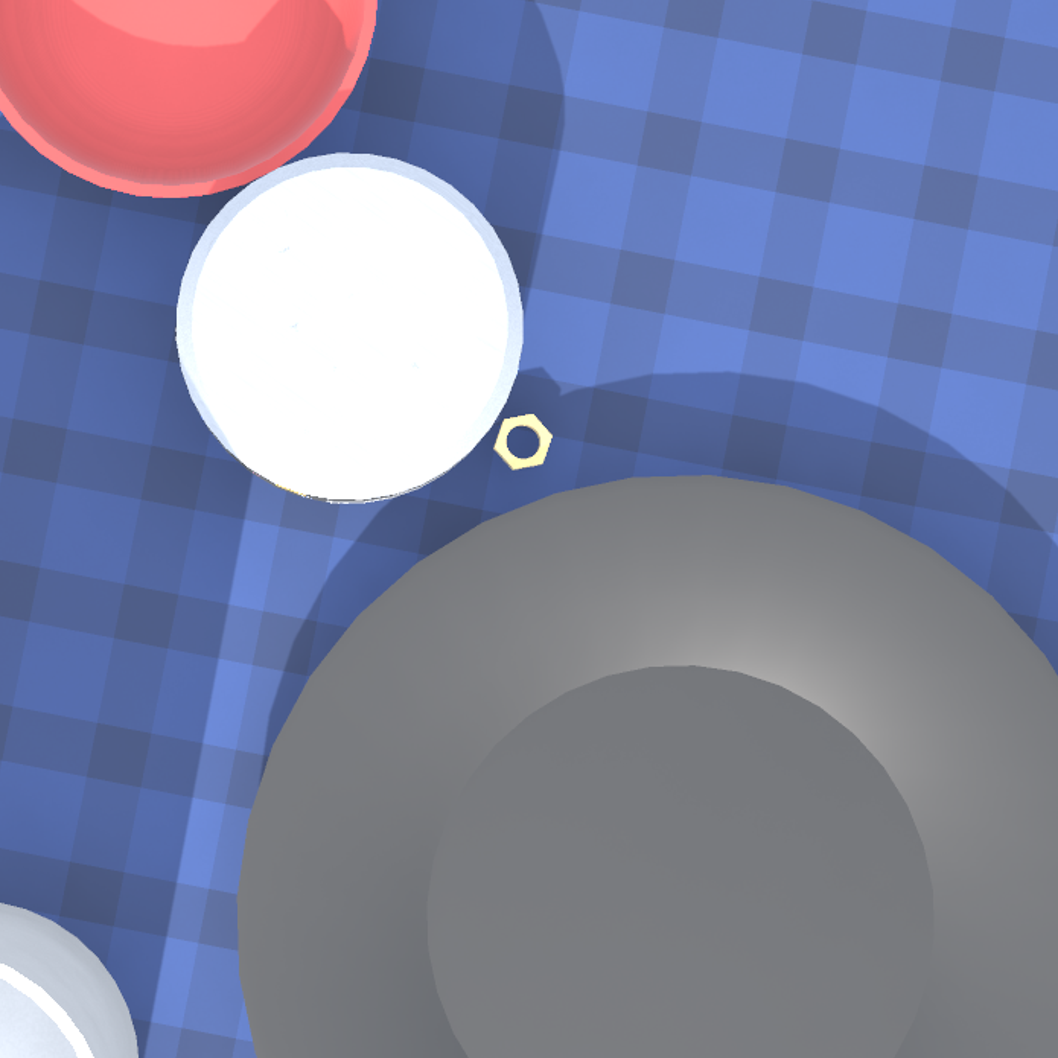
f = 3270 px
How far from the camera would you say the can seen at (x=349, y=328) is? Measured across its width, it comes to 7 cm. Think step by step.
Physical size = 7.0 cm (your figure)
Endpoints: (177, 328), (522, 328)
Size in pixels = 522 - 177 = 345 px
Distance = focal length × physical size / size in pixels = 3270 × 7.0 / 345 = 66.3 cm
